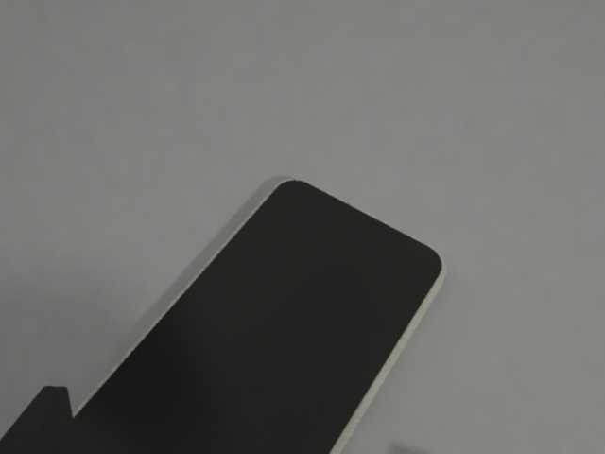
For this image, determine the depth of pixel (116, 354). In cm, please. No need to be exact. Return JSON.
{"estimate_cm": 19}
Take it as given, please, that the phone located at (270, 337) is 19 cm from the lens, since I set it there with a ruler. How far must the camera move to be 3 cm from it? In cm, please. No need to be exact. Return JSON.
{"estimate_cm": 16}
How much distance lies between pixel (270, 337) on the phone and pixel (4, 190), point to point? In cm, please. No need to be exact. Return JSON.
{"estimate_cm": 13}
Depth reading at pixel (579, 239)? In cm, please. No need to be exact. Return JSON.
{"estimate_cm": 22}
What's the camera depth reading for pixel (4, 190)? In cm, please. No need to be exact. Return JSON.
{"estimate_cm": 23}
